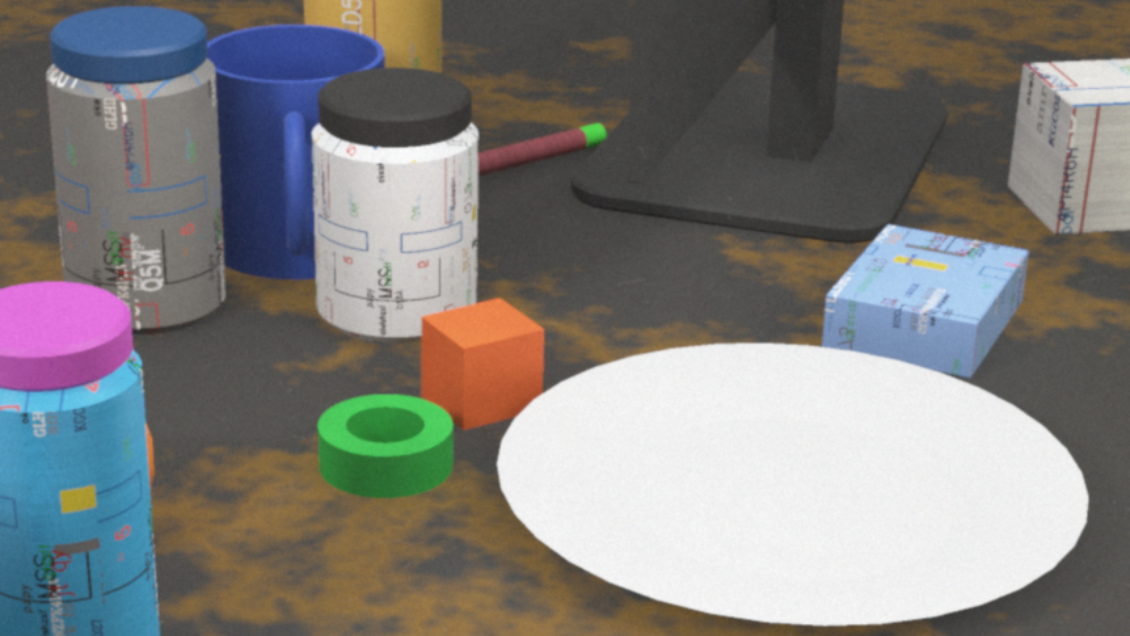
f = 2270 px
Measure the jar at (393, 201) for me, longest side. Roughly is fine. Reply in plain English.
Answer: It's about 12cm long.
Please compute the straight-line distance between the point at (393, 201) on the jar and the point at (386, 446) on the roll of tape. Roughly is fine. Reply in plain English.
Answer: Around 14cm.
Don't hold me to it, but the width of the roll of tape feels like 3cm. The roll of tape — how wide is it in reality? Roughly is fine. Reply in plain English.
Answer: Looks like 5cm.
